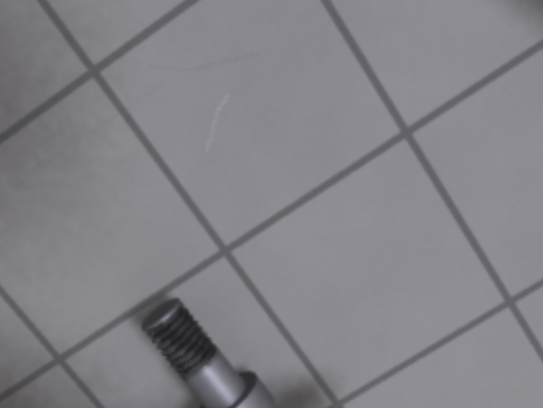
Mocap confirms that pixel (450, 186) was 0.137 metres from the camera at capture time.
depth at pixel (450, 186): 0.137 metres
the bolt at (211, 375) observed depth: 0.133 metres
